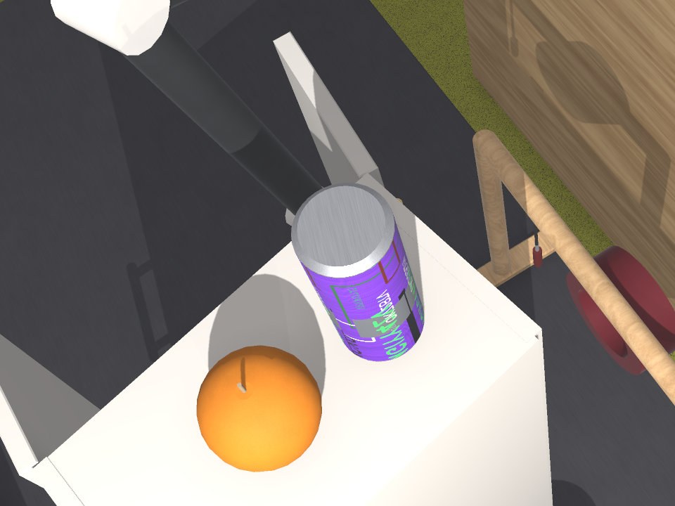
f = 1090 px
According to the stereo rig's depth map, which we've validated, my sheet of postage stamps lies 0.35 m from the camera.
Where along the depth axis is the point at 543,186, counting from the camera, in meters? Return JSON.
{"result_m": 2.398}
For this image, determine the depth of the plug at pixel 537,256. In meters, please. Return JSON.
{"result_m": 1.104}
